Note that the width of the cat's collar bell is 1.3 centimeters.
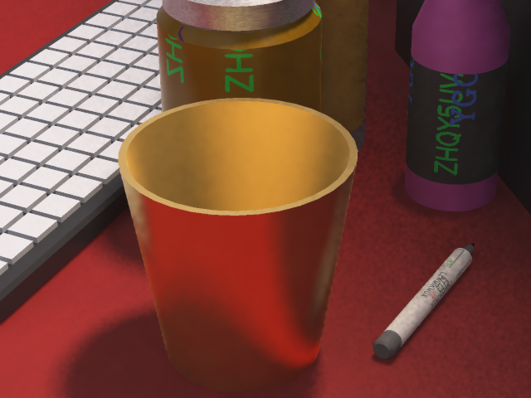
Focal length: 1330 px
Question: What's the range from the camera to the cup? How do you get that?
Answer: Actual size ≈ 7.9 cm
Edges: (145, 268), (345, 216)
Size in pixels = √((345 - 145)² + (268 - 216)²) = 207 px
Distance = focal length × actual size / size in pixels = 1330 × 7.9 / 207 = 50.8 cm
